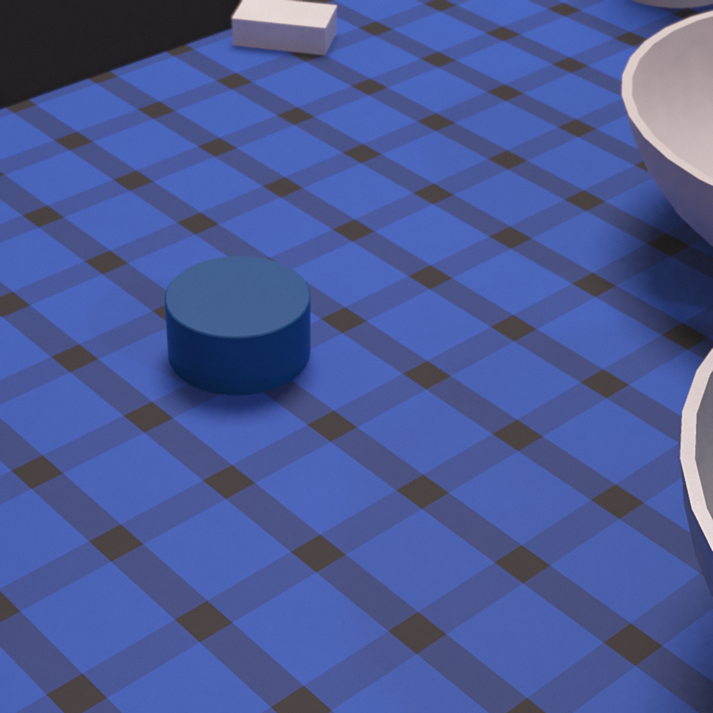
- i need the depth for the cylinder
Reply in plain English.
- The range from the camera to the cylinder is 447mm.
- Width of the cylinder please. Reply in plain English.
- For the cylinder, the width is 40mm.
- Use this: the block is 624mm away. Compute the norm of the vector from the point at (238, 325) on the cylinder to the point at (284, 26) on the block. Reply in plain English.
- The Euclidean distance from the point at (238, 325) on the cylinder to the point at (284, 26) on the block measures 212mm.
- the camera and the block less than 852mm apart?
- Yes
